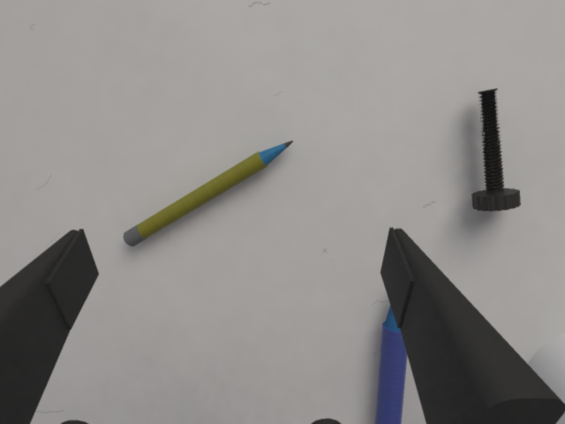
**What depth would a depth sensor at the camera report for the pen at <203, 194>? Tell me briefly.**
Maybe 19.8 cm.

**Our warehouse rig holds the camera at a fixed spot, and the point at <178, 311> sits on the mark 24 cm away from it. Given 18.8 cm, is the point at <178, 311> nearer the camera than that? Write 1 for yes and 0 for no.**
0

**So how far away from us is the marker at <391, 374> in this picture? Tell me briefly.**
That's 21.7 cm.

